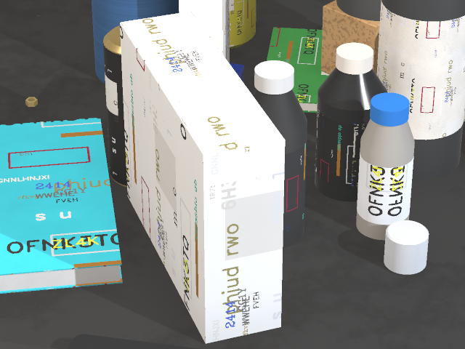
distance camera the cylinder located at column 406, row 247 1.154 metres.
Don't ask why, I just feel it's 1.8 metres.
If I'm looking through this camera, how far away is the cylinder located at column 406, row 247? 1.154 metres.
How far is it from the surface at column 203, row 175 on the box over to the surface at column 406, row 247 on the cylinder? 0.211 metres.
